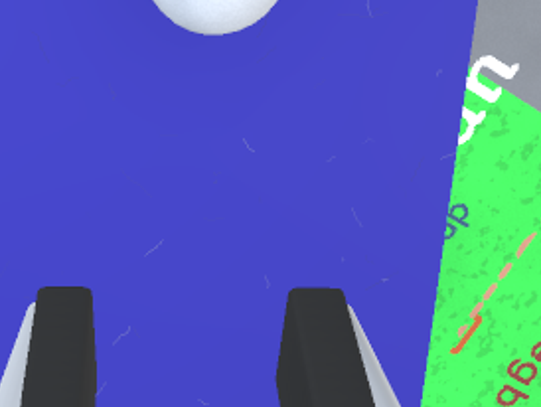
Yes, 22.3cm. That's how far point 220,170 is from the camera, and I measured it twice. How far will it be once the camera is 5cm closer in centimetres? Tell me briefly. That would be 17.3cm.
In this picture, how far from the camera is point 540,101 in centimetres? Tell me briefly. In camera coordinates, point 540,101 has a depth of 24.4cm.
